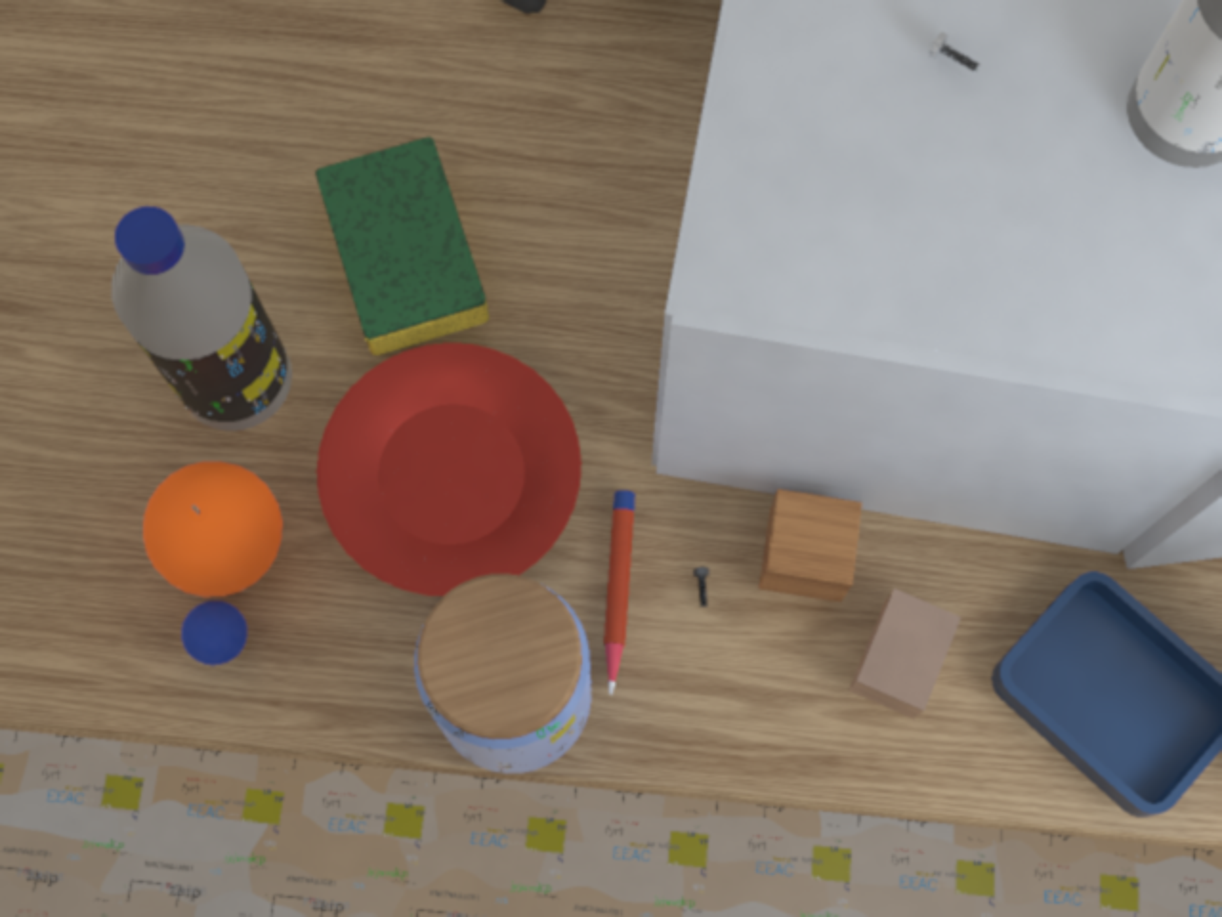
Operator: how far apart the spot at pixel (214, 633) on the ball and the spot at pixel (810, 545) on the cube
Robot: 32.2cm
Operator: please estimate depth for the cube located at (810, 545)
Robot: 88.1cm
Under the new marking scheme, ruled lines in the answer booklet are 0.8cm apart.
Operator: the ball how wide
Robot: 3.4cm
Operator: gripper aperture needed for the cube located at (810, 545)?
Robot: 4.7cm
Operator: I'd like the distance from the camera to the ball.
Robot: 87.8cm
